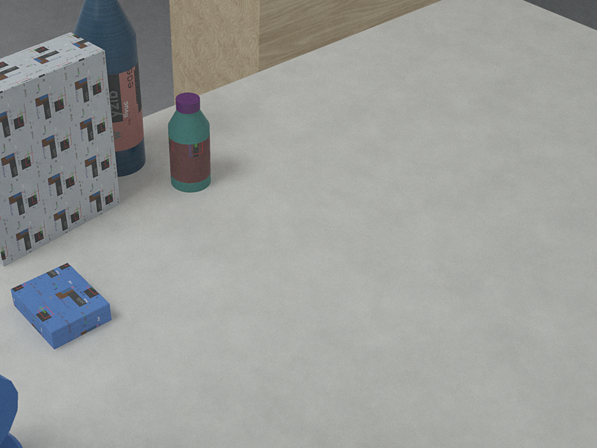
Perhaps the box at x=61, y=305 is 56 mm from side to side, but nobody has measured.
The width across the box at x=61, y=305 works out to 75 mm.
